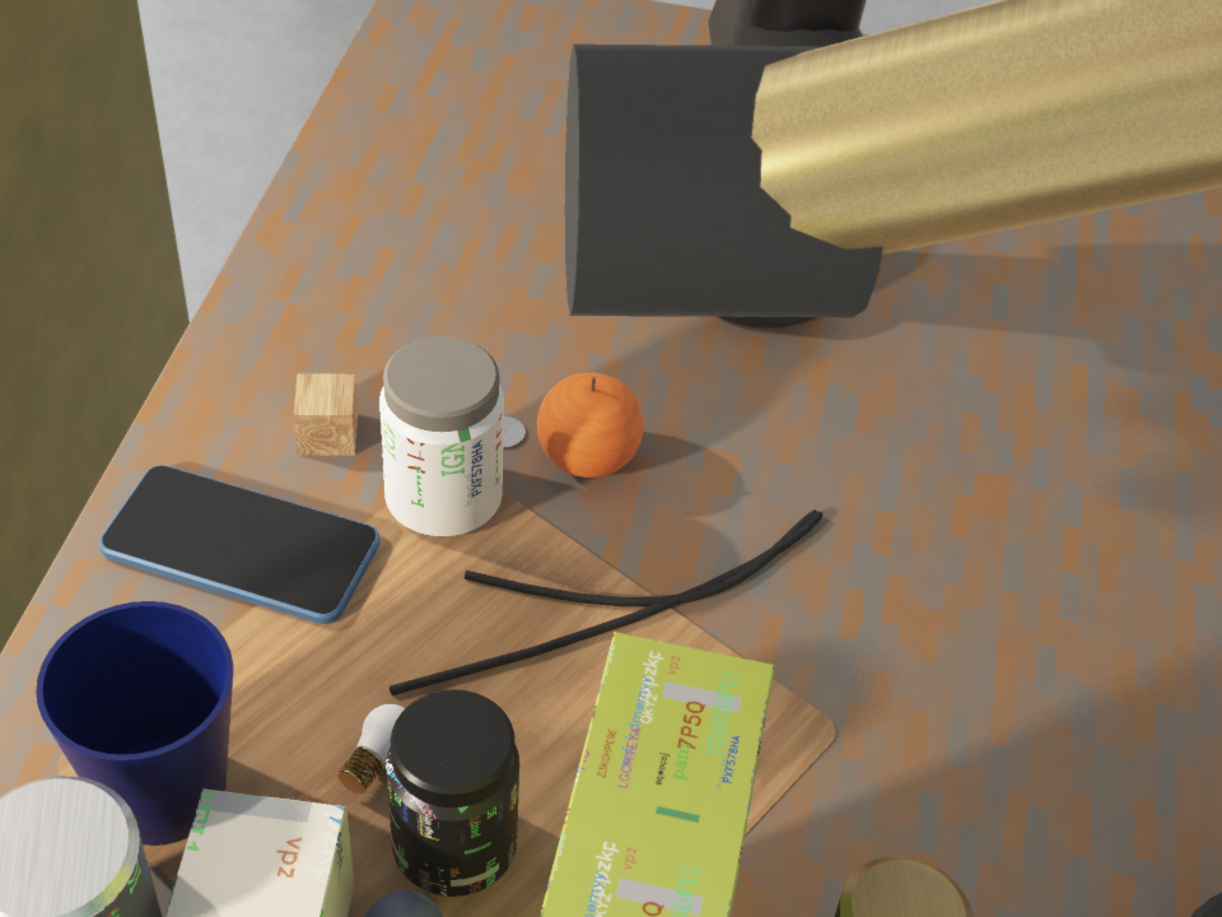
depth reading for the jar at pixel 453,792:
30 inches
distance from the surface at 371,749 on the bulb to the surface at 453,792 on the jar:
4.2 inches
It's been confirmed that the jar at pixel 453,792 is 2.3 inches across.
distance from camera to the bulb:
33.6 inches
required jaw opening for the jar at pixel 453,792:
2.3 inches
